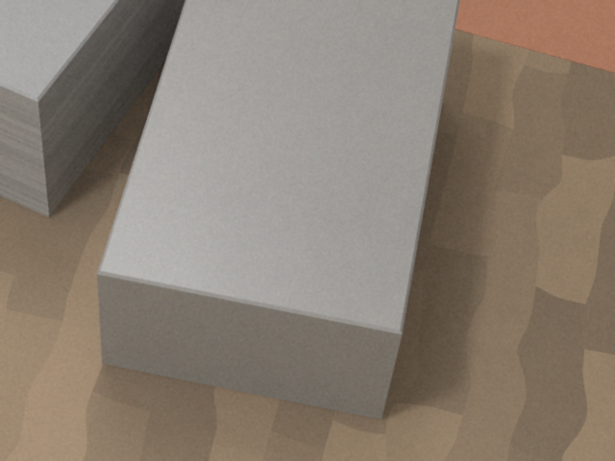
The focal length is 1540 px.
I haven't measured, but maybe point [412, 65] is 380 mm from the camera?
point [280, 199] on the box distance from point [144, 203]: 39 mm.
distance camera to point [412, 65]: 477 mm.
